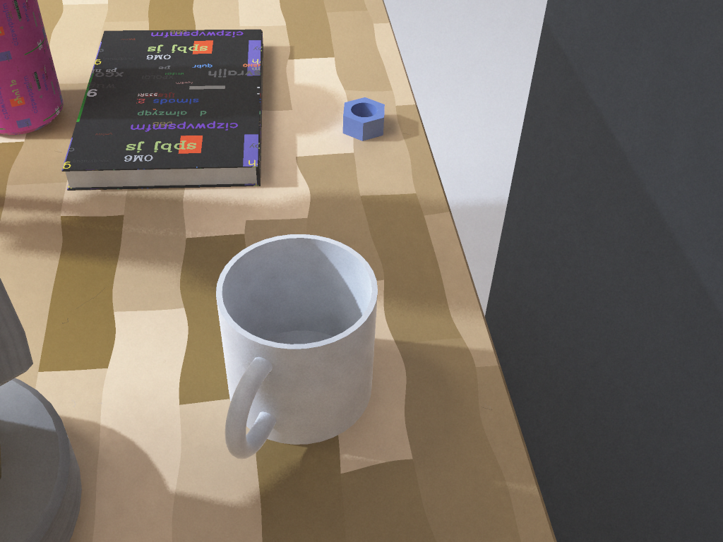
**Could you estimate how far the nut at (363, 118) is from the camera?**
About 25.2in

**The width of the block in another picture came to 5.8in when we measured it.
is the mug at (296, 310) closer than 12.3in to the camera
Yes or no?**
No

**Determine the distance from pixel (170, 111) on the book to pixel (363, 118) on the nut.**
About 5.9in

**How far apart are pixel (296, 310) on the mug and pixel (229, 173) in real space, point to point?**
About 6.1in

